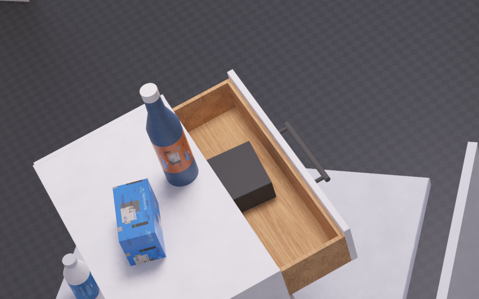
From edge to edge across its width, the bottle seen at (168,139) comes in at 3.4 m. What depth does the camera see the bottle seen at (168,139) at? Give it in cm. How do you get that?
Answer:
3.4 m can't be right, so I'll go by the picture.
Real size ≈ 5.8 cm
Edges: (150, 140), (182, 128)
Apparent size = √((182 - 150)² + (140 - 128)²) = 34 px
Focal length ≈ 1380 px
Distance = focal length × real size / apparent size = 1380 × 5.8 / 34 = 235.4 cm
